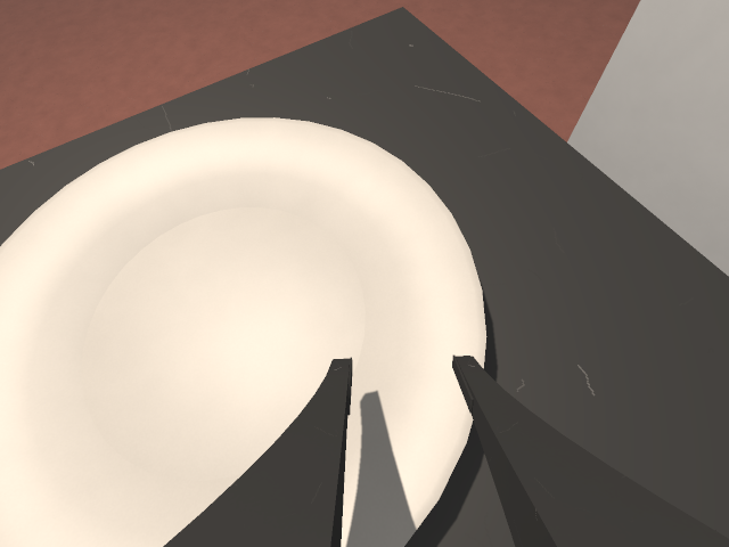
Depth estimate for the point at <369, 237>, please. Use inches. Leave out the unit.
6.8
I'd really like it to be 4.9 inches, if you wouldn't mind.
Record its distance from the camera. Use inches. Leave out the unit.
6.8
